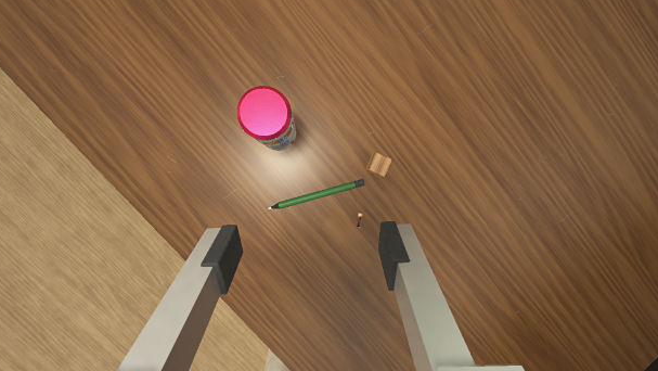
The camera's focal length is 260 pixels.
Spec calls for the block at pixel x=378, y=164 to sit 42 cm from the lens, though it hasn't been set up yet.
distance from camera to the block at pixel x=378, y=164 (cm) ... 38
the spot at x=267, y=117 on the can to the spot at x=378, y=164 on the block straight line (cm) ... 18
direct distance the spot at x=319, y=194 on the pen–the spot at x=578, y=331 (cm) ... 51
